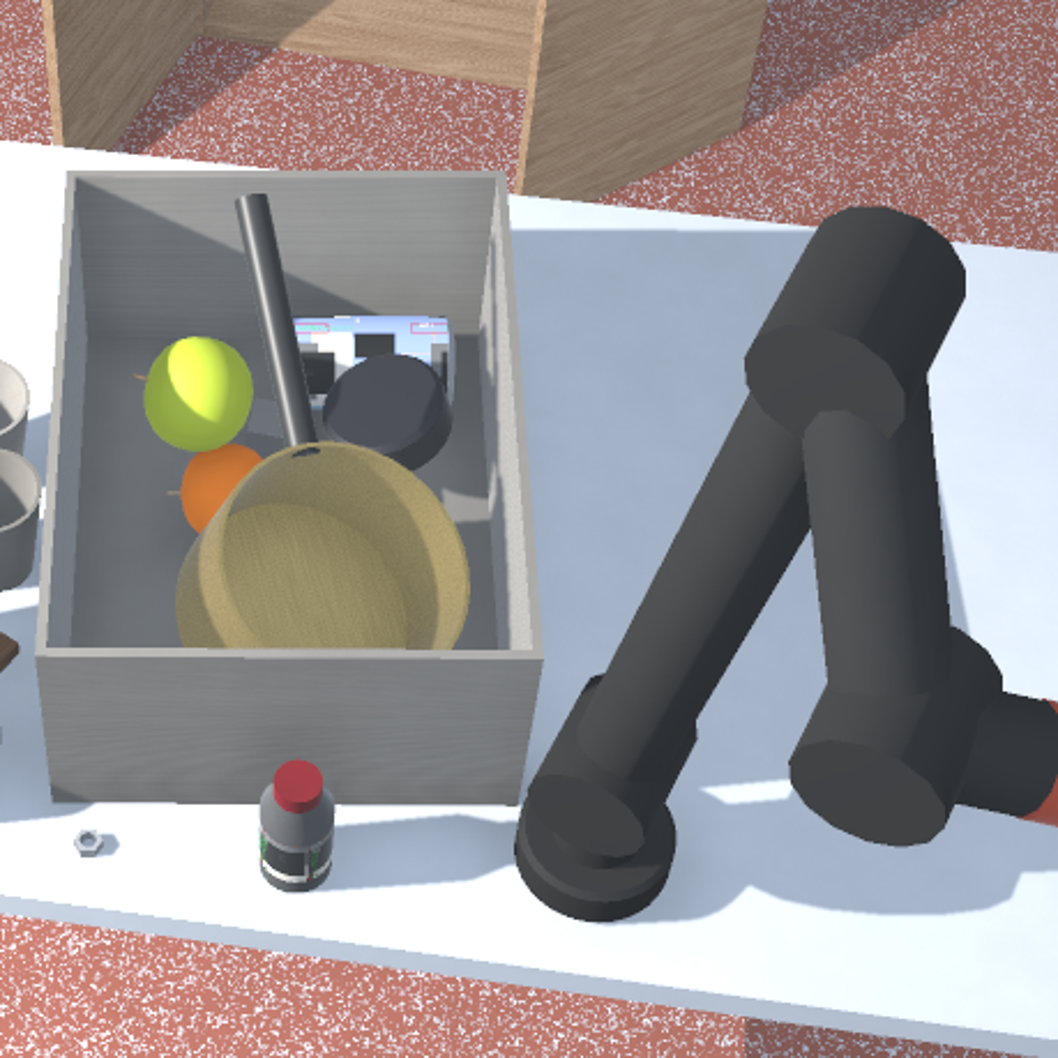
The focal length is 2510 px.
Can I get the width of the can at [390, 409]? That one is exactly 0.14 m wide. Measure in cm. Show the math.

Real size = 14.0 cm (from the question)
There's nothing to calculate: the width is 14.0 cm.
